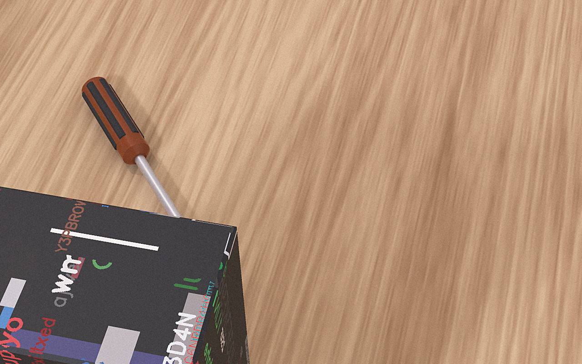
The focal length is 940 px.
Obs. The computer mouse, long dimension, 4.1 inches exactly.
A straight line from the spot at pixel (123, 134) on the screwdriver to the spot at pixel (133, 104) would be 1.3 inches long.
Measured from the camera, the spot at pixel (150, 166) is 15.9 inches away.
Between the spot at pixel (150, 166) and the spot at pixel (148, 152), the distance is 0.4 inches.
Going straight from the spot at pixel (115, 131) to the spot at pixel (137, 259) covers 9.4 inches.
